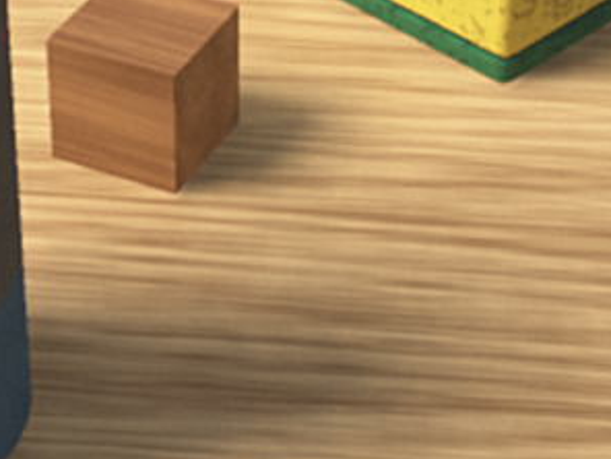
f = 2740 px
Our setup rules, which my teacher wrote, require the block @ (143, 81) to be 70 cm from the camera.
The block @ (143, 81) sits 53.7 cm from the camera.
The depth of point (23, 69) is 58.6 cm.
